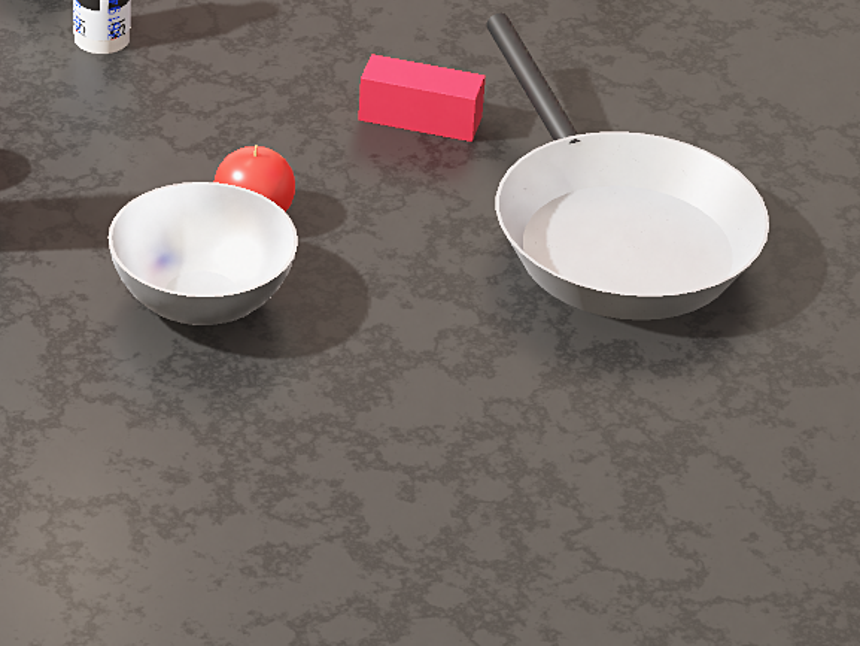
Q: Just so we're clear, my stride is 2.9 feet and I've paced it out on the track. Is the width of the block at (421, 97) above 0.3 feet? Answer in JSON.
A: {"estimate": false}
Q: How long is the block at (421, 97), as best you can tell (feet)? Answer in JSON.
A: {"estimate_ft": 0.4}
